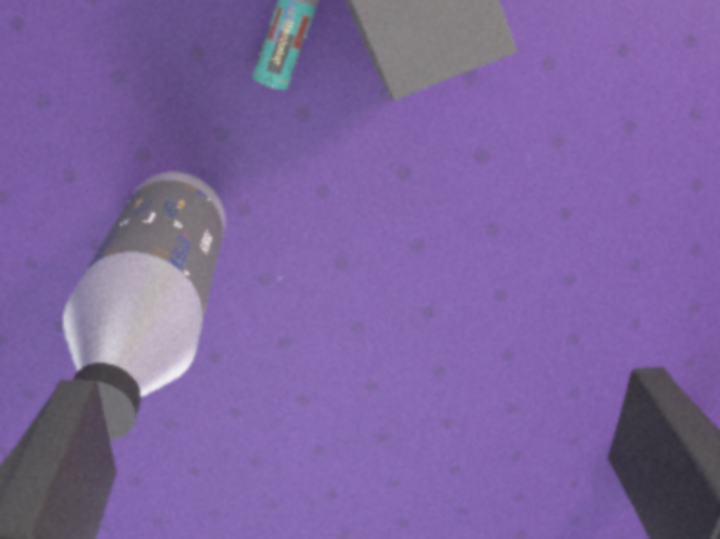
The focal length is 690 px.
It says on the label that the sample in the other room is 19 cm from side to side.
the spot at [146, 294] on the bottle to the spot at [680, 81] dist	35.5 cm
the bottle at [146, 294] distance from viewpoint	29 cm
